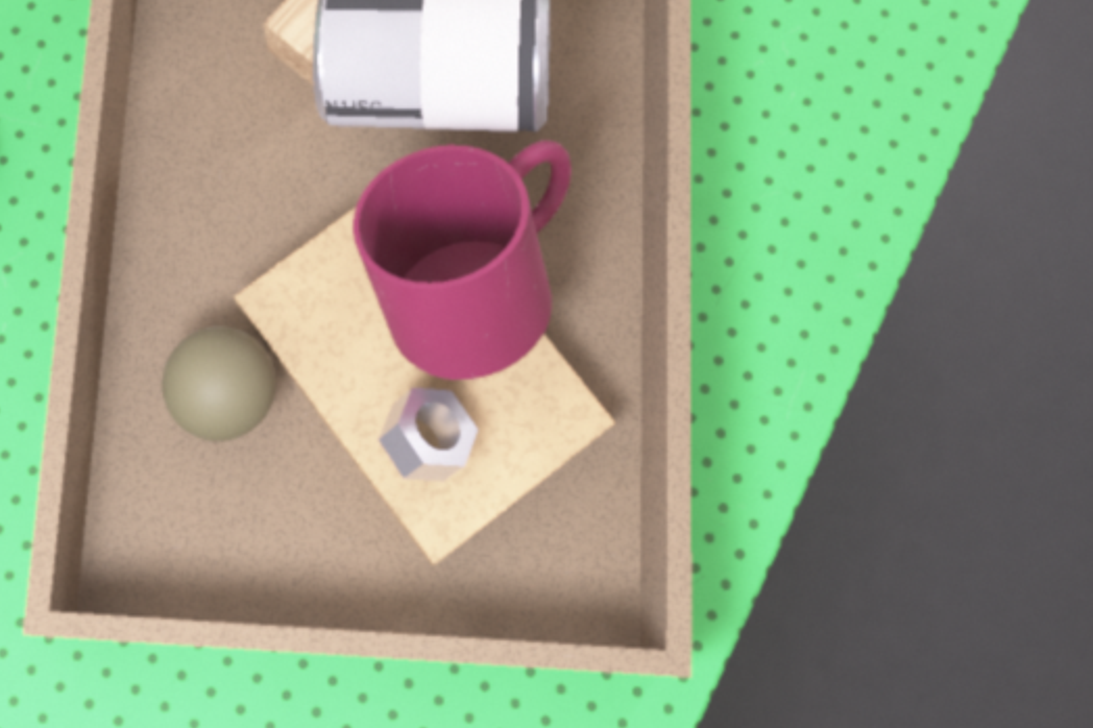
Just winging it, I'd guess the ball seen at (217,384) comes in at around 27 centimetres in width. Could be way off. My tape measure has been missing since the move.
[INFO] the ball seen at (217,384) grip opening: 5.5 centimetres.
